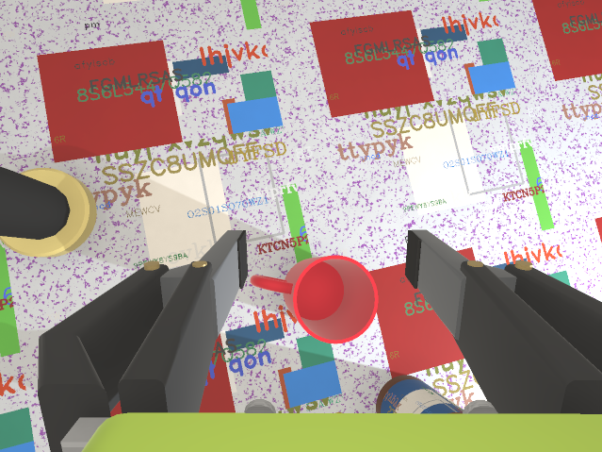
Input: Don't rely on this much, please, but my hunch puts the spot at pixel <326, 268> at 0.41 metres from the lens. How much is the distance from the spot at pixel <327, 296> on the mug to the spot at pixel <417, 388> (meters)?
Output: 0.128 metres.
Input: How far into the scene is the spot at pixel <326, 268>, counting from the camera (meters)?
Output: 0.401 metres.
